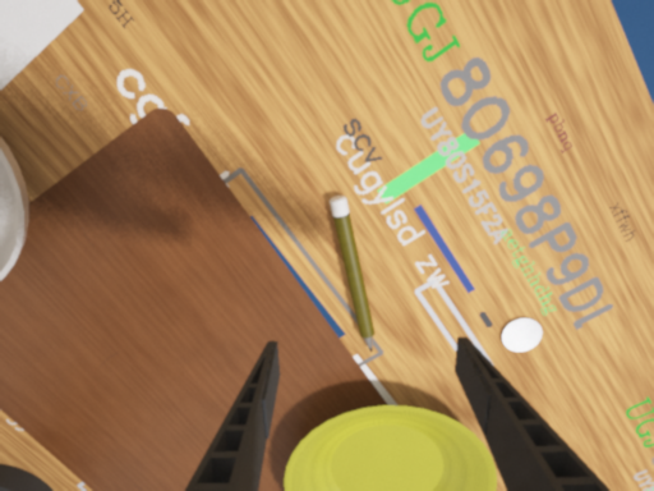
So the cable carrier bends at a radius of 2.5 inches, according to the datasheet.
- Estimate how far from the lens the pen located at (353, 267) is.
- 9.8 inches
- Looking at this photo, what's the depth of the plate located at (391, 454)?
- 12.1 inches
